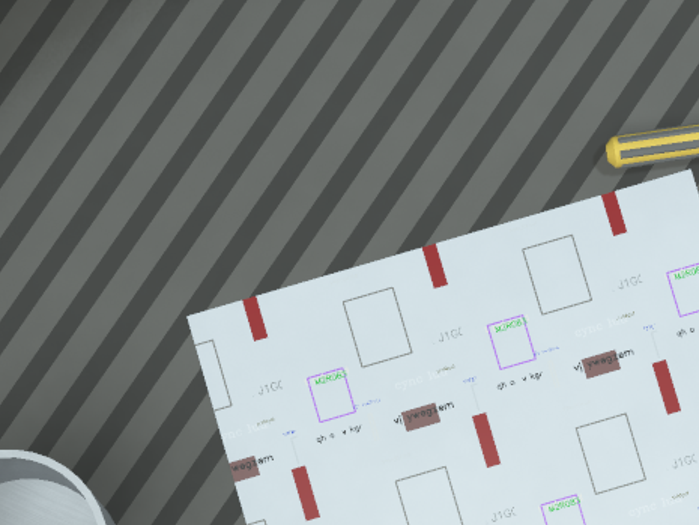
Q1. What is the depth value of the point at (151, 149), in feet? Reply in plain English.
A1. The point at (151, 149) sits about 6.5 ft away.

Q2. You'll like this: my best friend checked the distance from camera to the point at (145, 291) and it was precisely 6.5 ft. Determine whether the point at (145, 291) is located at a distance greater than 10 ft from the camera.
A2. Nope.

